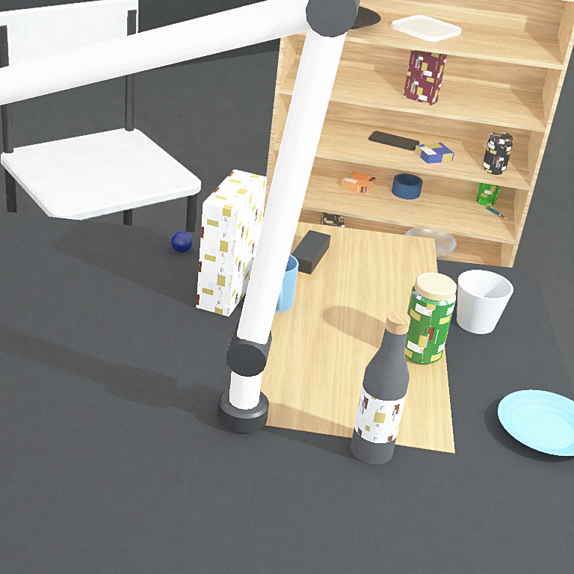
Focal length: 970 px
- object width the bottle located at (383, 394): 0.06 metres
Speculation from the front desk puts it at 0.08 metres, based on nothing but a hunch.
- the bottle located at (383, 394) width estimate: 0.06 metres
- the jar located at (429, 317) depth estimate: 1.5 metres
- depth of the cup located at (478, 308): 1.61 metres
